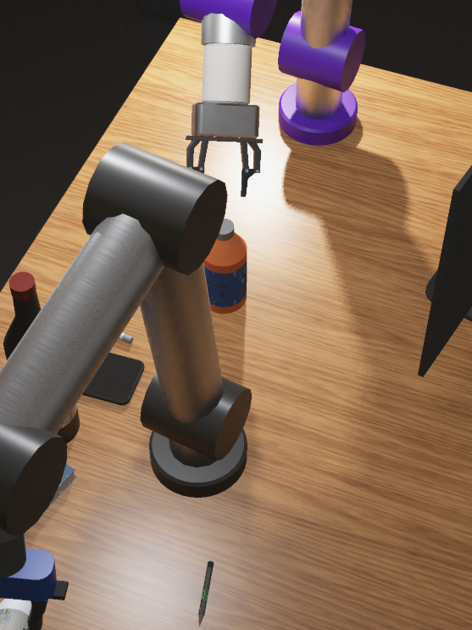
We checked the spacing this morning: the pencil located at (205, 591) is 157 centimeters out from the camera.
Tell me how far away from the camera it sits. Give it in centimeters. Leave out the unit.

157

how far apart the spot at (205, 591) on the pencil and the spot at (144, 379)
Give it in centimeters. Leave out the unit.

34

